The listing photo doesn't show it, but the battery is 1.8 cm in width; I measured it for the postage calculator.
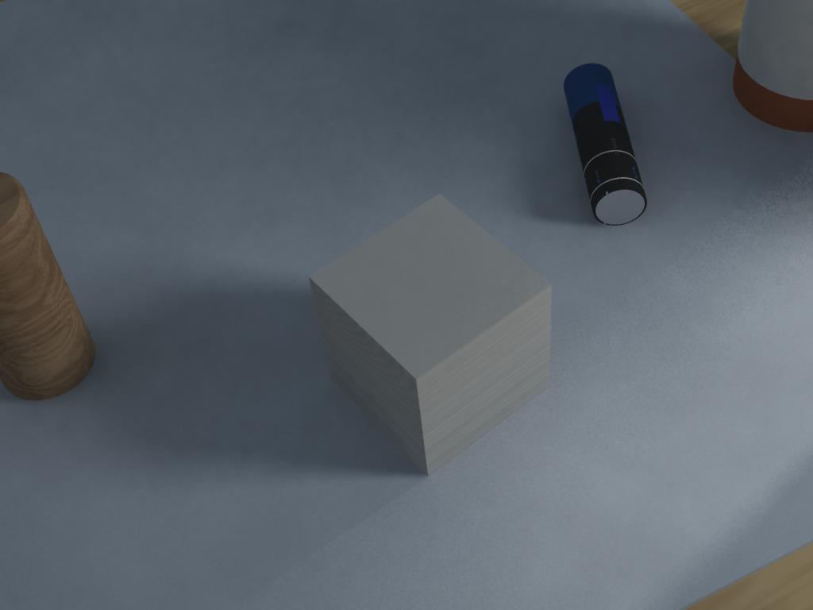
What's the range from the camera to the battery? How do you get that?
Real size = 1.8 cm (from the question)
Edge pixels: (578, 150), (629, 138)
Size in pixels = sqrt((629 - 578)**2 + (150 - 138)**2) = 52 px
Focal length ~ 1200 px
Distance = focal length * real size / size in pixels = 1200 * 1.8 / 52 = 41.5 cm
